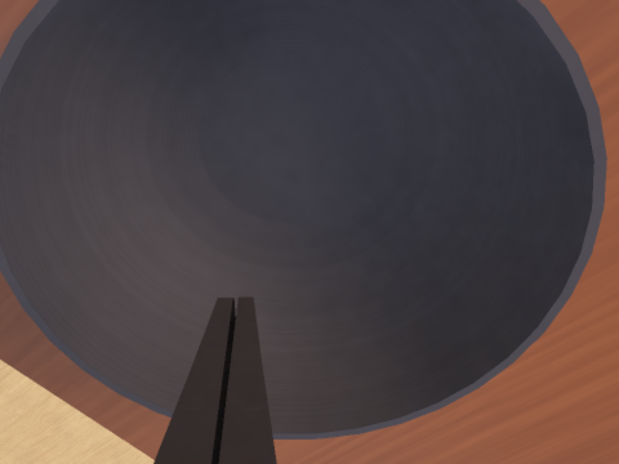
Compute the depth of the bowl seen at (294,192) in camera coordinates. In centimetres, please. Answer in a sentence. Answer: The bowl seen at (294,192) has a depth from the camera of 23 cm.
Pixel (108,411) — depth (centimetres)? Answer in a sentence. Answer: The camera depth at pixel (108,411) is 30 cm.
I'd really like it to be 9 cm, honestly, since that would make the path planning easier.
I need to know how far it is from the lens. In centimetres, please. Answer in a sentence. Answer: The range from the camera to pixel (108,411) is 30 cm.
